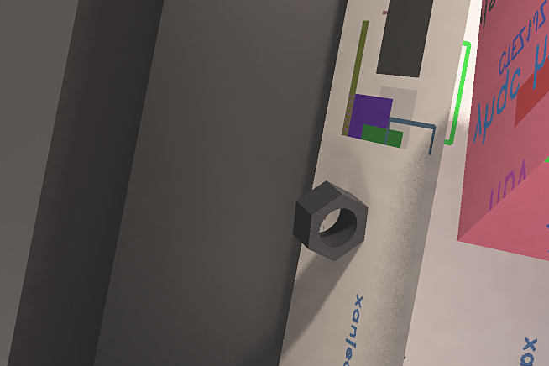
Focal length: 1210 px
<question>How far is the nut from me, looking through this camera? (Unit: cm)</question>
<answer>approx. 30.5 cm</answer>
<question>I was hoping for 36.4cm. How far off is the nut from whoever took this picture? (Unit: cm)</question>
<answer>approx. 30.5 cm</answer>
